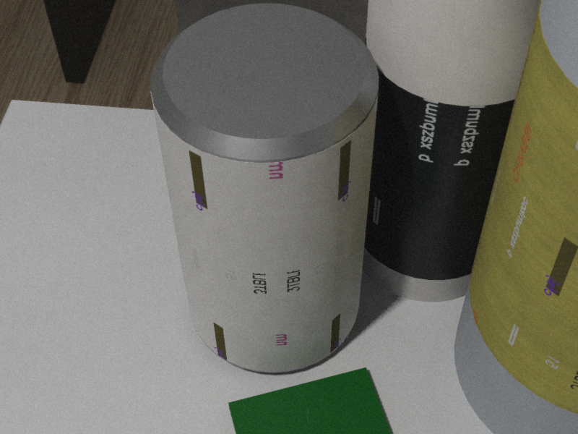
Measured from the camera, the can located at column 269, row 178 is 24.1 centimeters away.
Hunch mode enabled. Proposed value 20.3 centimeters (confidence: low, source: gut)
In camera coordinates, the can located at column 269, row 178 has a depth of 24.1 centimeters.
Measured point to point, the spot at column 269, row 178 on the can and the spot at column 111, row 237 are 14.7 centimeters apart.
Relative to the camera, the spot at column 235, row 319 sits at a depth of 30 centimeters.
